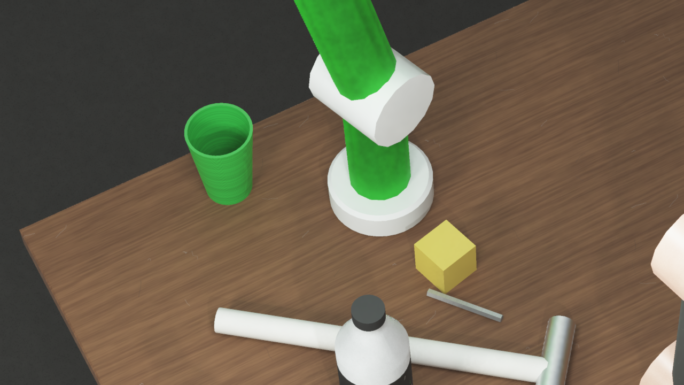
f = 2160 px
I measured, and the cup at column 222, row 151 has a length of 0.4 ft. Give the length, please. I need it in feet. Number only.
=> 0.4
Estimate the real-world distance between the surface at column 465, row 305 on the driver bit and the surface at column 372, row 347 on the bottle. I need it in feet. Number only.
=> 0.8
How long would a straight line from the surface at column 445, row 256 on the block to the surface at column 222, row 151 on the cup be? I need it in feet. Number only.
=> 1
